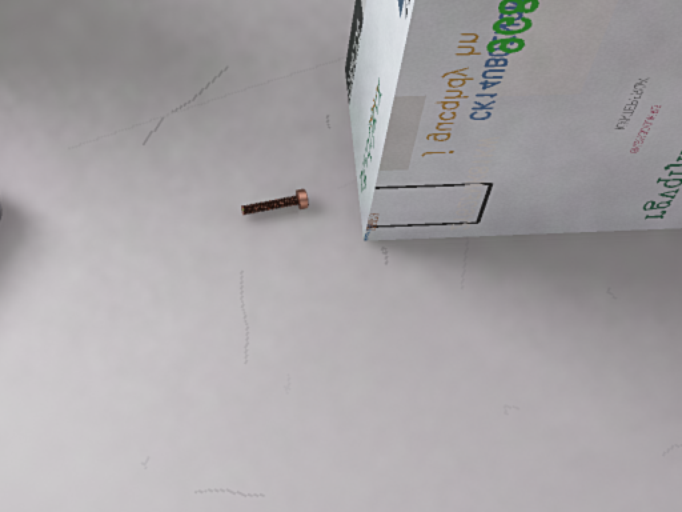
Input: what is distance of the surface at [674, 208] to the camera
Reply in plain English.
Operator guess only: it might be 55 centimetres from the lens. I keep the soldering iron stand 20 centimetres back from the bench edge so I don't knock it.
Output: Roughly 42.3 centimetres from the viewpoint.
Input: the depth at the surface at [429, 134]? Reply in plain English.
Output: 37.6 centimetres, roughly.
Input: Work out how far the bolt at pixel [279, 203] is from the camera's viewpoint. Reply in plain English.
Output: I'd estimate 42.4 centimetres.
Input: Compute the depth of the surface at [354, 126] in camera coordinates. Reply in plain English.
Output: Around 43.2 centimetres.
